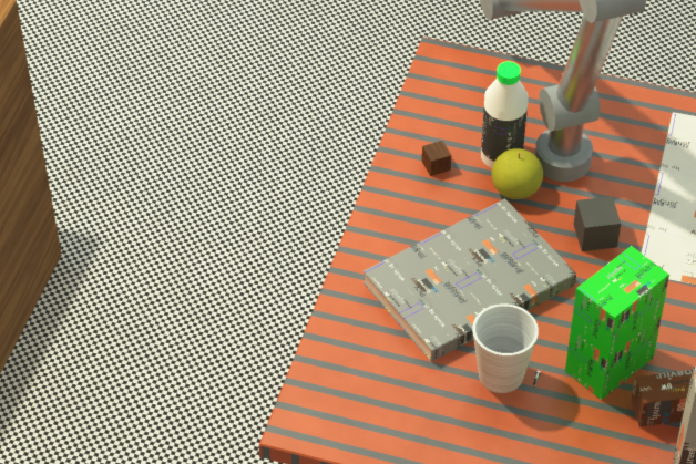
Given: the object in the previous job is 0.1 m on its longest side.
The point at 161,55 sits 4.03 m from the camera.
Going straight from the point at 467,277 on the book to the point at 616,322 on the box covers 0.27 m.
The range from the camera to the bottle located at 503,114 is 2.56 m.
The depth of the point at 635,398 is 2.37 m.
